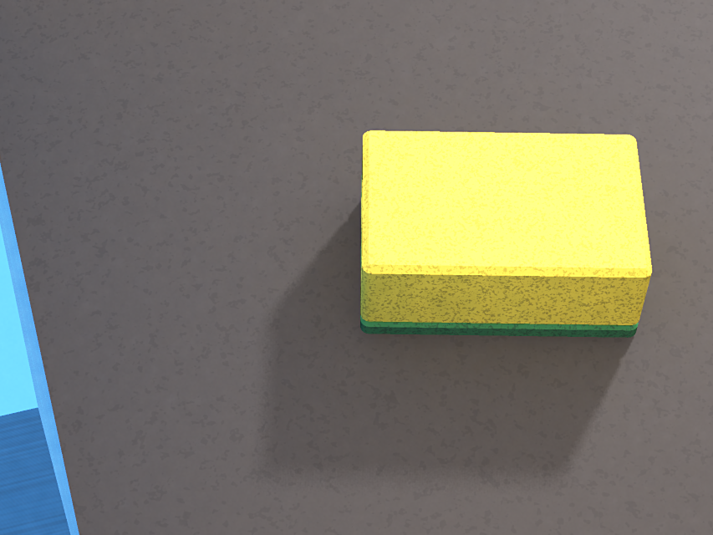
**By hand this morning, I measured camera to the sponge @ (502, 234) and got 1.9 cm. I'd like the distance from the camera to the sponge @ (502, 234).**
About 52.4 cm, going by the photo. Is 1.9 cm a typo?

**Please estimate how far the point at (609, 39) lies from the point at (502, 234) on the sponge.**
13.4 cm.

